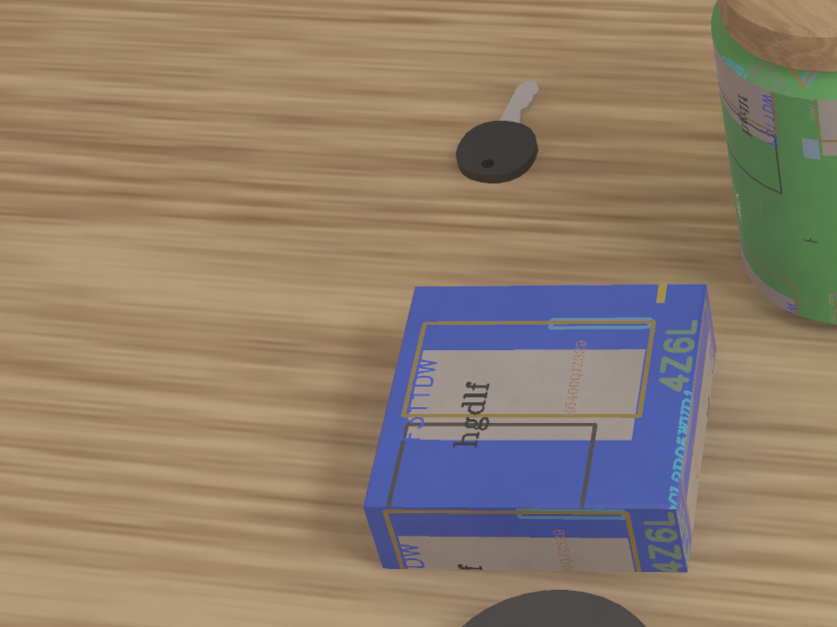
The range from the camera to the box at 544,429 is 673 millimeters.
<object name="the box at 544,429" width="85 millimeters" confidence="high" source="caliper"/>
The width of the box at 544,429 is 85 millimeters.
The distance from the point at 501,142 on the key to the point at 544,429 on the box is 143 millimeters.
